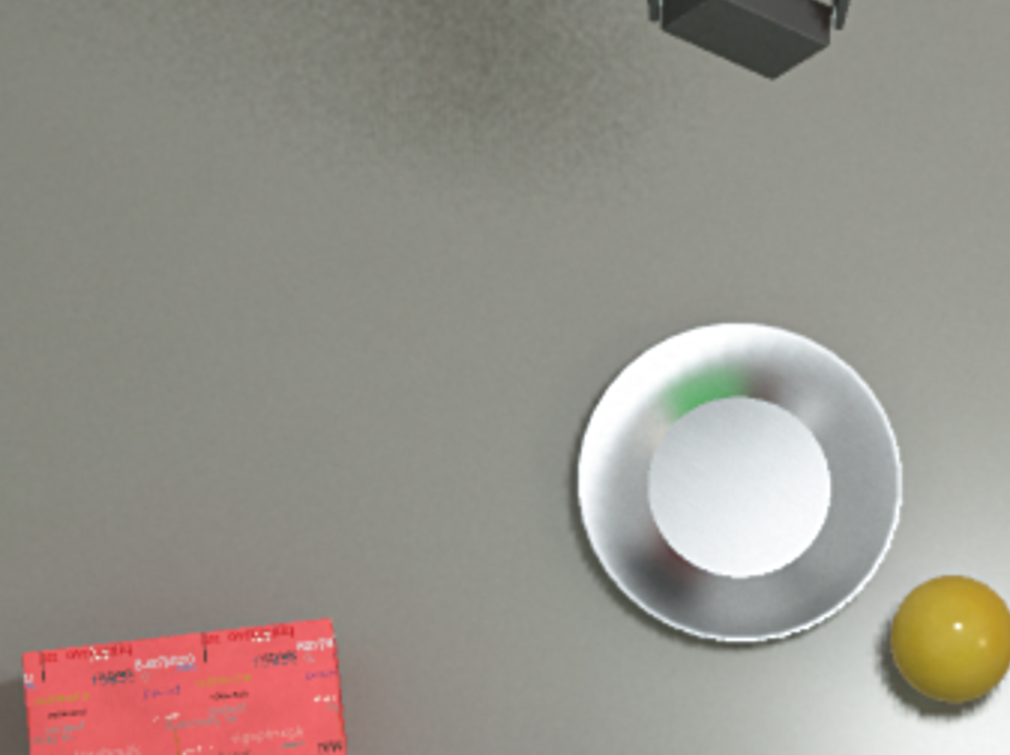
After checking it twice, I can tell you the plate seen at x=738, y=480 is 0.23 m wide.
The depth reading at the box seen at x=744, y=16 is 3.33 m.
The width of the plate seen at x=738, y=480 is 0.23 m.
